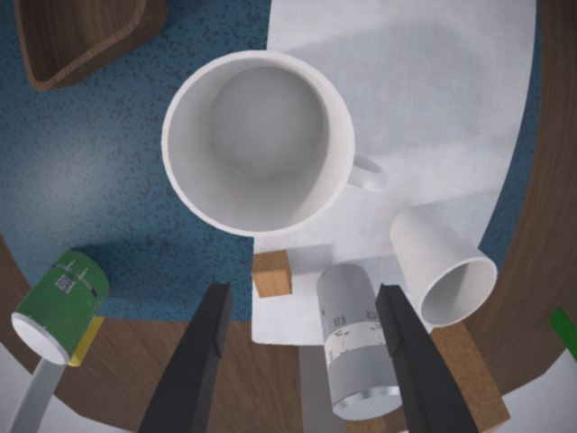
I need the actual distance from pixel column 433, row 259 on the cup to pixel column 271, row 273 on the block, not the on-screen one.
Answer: About 4.9 inches
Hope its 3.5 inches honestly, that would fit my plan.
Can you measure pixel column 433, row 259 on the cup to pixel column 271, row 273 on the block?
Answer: About 4.9 inches
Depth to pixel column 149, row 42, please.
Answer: About 6.2 inches
